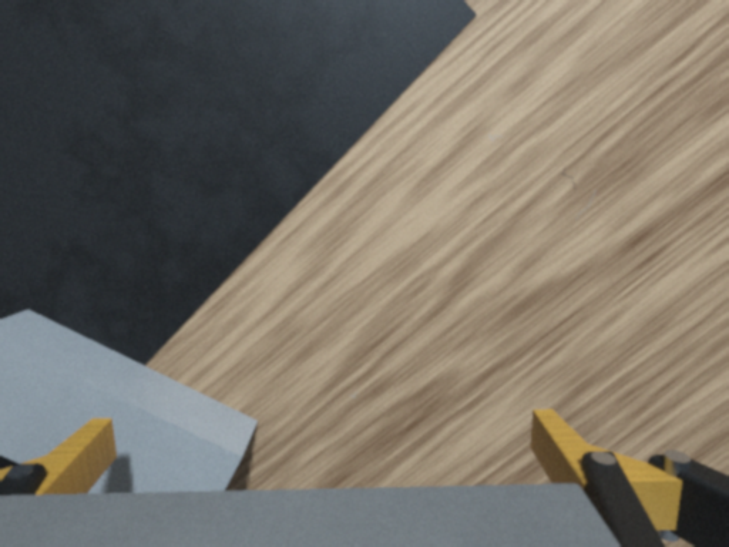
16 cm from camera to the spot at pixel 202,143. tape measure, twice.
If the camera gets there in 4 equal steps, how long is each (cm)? 4 cm.
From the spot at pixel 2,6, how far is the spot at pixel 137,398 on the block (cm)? 12.4 cm.
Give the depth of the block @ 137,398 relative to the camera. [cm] 15.3 cm.
